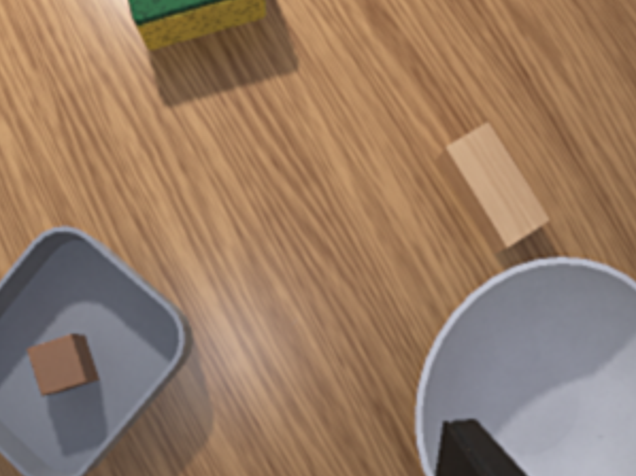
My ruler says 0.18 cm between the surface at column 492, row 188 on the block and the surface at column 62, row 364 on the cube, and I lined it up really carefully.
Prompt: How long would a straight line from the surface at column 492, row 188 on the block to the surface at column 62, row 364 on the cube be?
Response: It looks closer to 23.6 cm, so I'd double-check that 0.18 cm.

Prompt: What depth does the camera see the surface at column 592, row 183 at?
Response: 38.4 cm.

